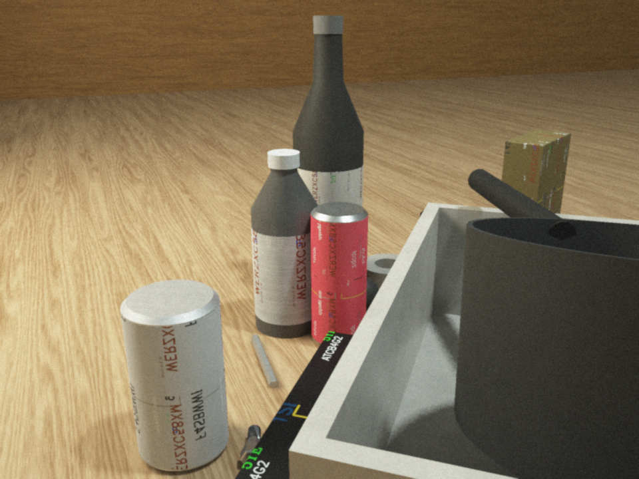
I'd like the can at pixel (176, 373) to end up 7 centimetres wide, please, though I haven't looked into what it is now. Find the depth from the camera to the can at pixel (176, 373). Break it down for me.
True size ≈ 6.4 cm
Edge pixels: (129, 379), (224, 372)
Apparent size = √((224 - 129)² + (379 - 372)²) = 95 px
Focal length ≈ 610 px
Distance = focal length × true size / apparent size = 610 × 6.4 / 95 = 41.1 cm
